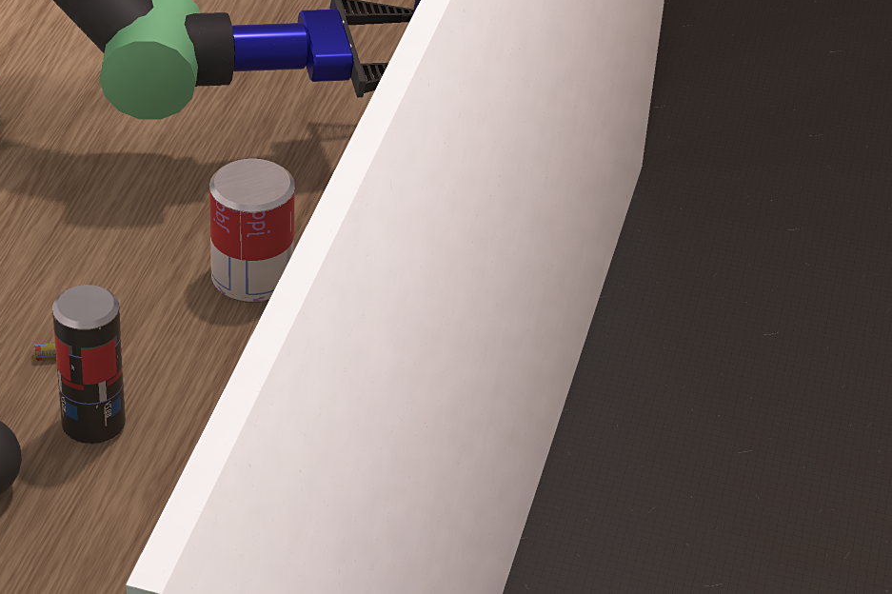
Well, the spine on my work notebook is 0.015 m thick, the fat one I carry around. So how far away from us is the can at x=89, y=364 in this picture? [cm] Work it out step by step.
Real span ≈ 5.2 cm
Edges: (57, 366), (122, 362)
Apparent span = √((122 - 57)² + (366 - 362)²) = 65 px
Focal length ≈ 2190 px
Distance from the camera = focal length · real span / apparent span = 2190 · 5.2 / 65 = 175.2 cm
